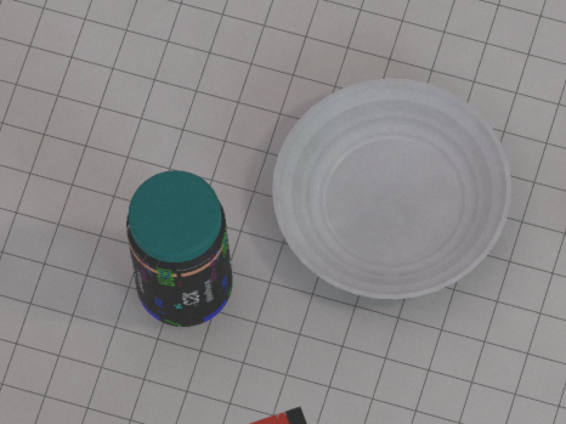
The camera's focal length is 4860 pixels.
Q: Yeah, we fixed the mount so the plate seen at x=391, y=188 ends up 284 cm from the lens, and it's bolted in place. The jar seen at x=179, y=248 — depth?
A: 271 cm.
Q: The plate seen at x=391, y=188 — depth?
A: 284 cm.
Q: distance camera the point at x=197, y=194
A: That's 272 cm.
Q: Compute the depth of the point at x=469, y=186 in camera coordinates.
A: 283 cm from the camera.
